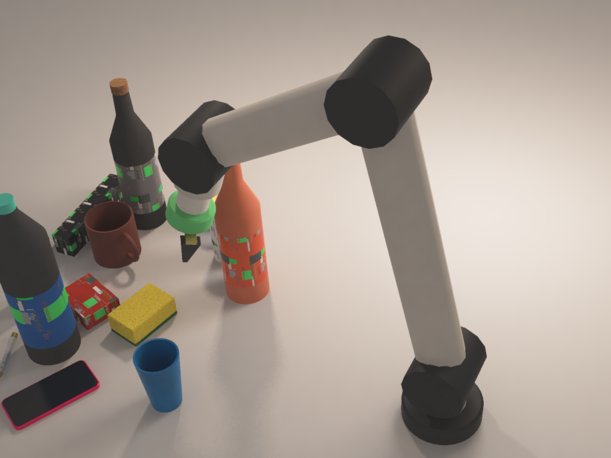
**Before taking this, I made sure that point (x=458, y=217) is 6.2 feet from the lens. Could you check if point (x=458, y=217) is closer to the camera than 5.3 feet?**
no

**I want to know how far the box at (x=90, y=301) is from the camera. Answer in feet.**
roughly 5.6 feet

